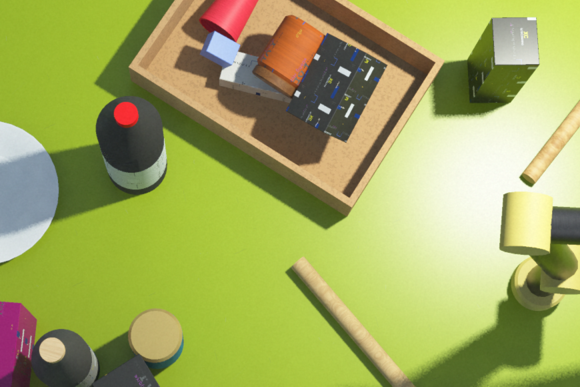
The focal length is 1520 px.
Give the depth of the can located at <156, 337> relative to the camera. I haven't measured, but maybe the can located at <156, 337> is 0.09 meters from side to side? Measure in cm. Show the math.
Real span ≈ 7.2 cm
Opposite edges: (129, 343), (182, 333)
Span in pixels = sqrt((182 - 129)^2 + (343 - 333)^2) = 54 px
Depth = focal length * real span / span in pixels = 1520 * 7.2 / 54 = 202.7 cm
